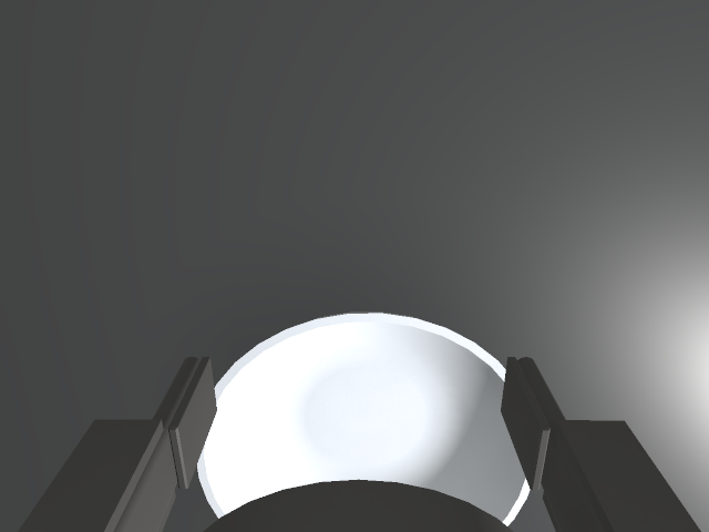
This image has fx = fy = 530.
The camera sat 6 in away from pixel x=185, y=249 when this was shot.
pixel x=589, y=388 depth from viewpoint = 7 in
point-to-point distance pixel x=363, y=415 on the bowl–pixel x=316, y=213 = 3 in
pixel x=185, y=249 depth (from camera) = 6 in
